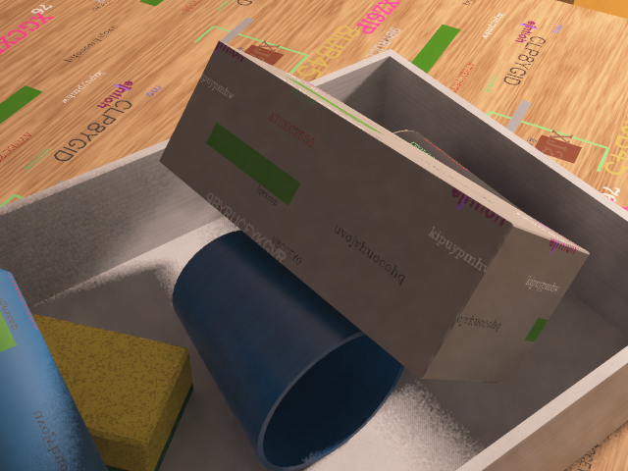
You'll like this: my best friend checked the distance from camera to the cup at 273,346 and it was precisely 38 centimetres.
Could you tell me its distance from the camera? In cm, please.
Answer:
38 centimetres.
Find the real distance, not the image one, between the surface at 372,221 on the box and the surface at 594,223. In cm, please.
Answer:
17 centimetres.
